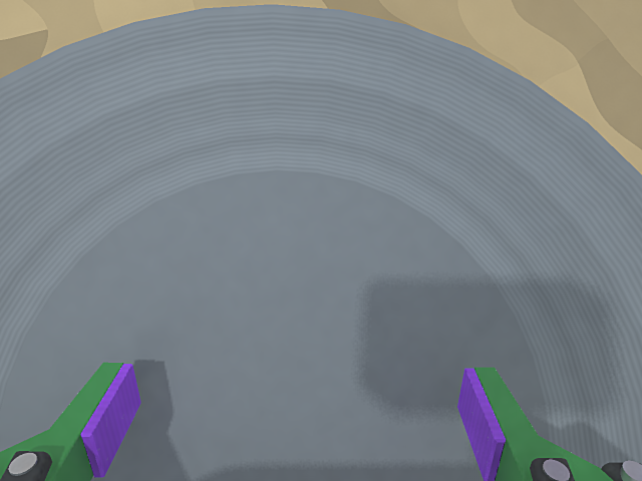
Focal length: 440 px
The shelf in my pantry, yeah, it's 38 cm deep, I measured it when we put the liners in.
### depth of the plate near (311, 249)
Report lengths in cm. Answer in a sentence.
It's roughly 13.8 cm from the lens.

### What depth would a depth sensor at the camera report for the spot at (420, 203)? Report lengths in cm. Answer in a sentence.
I'd estimate 14.4 cm.

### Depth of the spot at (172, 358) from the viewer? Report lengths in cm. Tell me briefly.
Maybe 12.6 cm.

